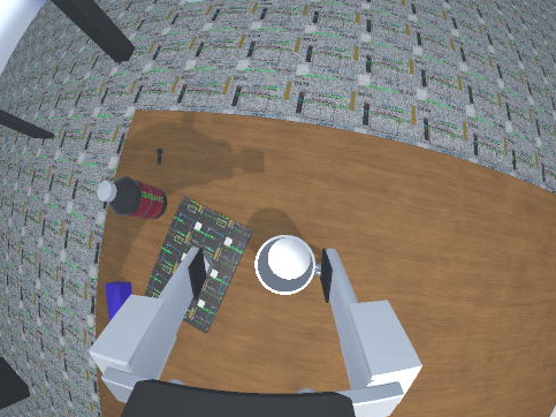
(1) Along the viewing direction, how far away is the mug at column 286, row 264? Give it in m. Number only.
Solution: 0.408
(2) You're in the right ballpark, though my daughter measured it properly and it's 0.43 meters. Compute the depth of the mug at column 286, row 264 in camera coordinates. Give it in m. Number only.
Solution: 0.43
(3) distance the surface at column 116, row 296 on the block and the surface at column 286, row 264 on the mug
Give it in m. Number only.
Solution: 0.347
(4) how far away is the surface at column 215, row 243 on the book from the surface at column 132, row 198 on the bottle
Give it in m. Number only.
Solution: 0.165
